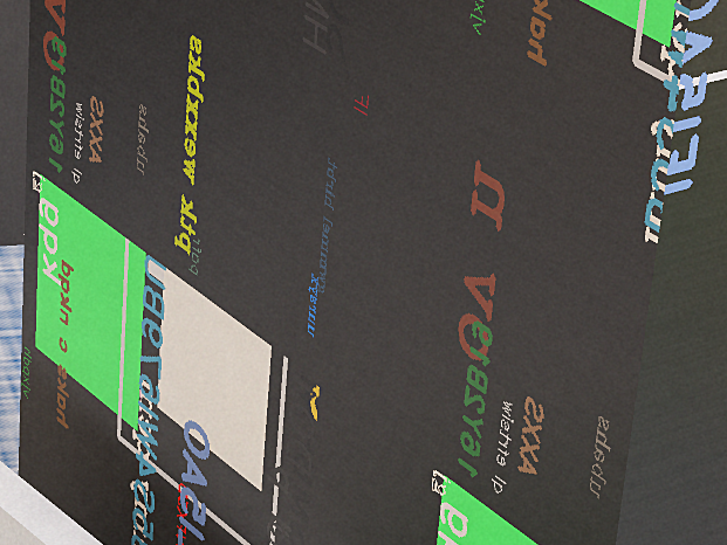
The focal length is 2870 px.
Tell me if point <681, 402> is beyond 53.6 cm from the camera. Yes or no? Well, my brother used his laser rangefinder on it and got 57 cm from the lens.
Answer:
yes
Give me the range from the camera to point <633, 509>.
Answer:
57.5 cm
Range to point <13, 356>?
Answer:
98.9 cm
